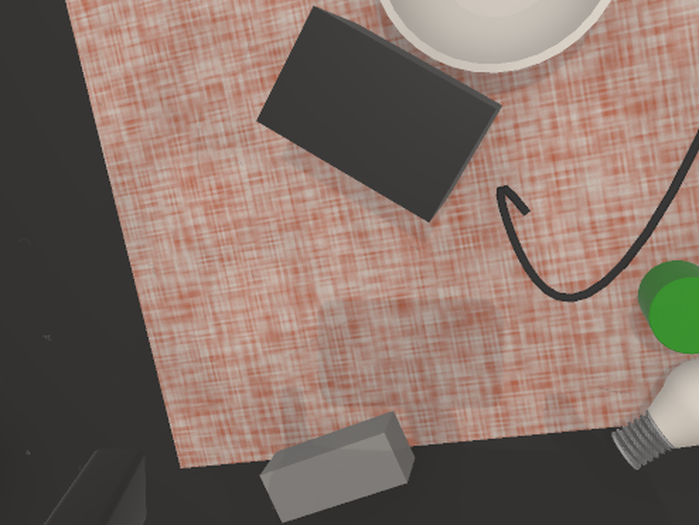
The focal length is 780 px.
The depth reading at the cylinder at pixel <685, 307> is 27.8 cm.
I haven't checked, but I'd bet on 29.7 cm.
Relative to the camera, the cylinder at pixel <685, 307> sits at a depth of 27.8 cm.
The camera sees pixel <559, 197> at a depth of 30.9 cm.
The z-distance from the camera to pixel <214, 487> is 37.2 cm.
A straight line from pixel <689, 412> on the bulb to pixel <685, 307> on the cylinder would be 3.9 cm long.
